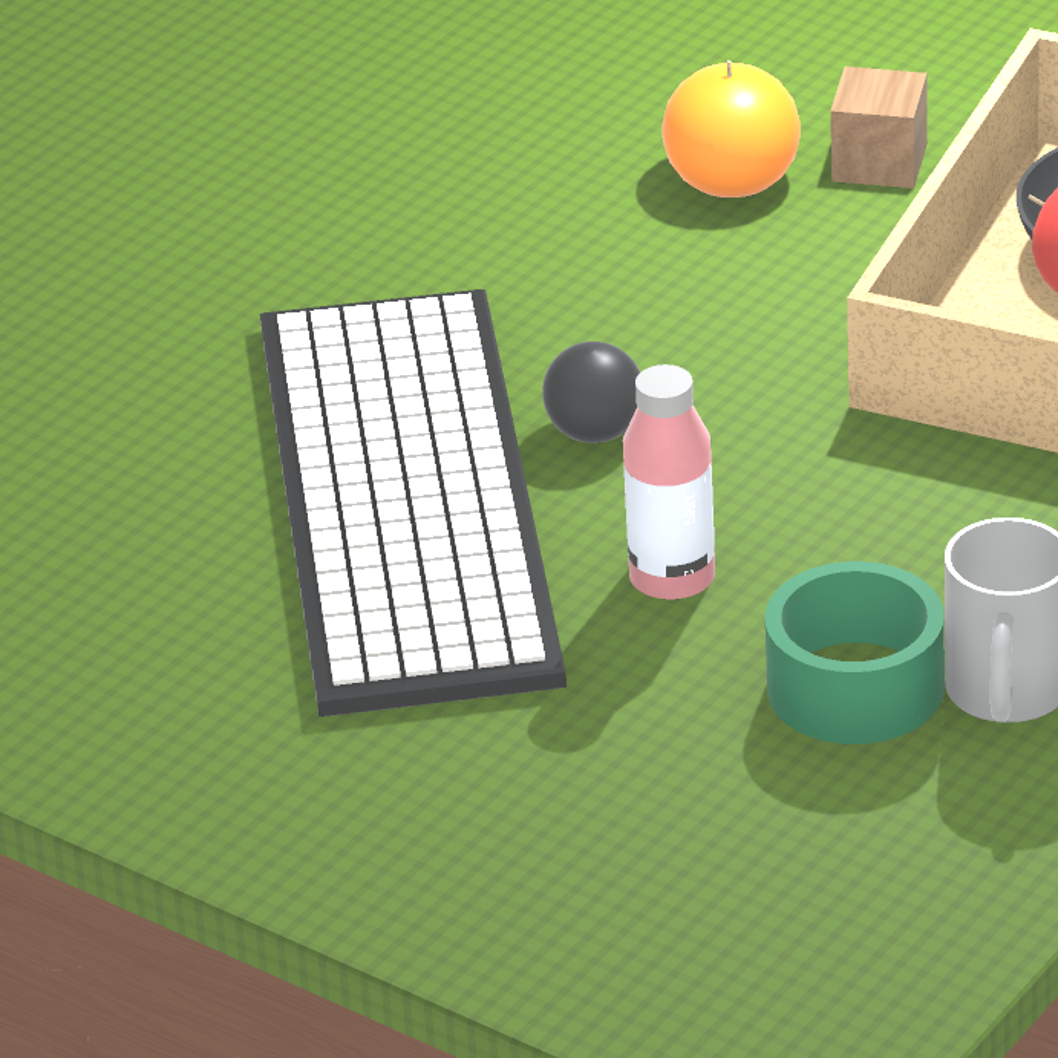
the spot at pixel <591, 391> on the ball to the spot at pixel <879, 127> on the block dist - 0.31 meters.
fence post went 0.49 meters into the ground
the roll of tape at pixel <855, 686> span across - 0.09 meters.
